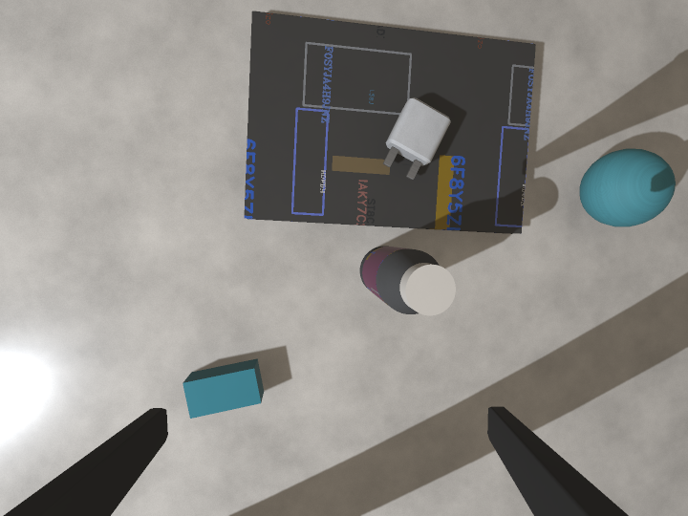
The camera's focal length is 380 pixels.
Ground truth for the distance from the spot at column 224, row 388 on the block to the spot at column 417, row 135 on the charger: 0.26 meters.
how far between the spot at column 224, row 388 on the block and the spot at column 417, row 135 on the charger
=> 0.26 meters
